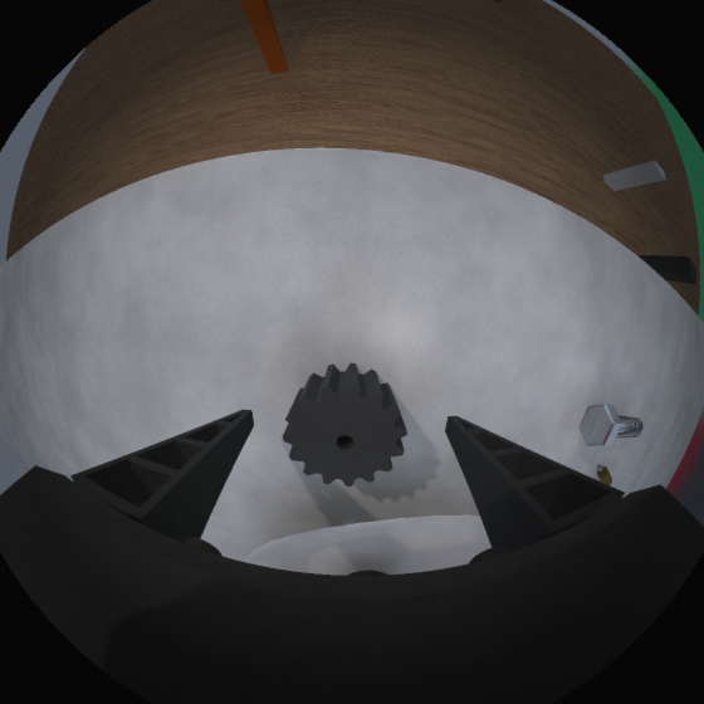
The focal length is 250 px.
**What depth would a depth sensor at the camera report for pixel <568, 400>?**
It's about 10.4 cm away.

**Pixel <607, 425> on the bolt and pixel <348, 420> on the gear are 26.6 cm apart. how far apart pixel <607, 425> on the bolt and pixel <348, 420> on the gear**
The answer is 26.6 cm.

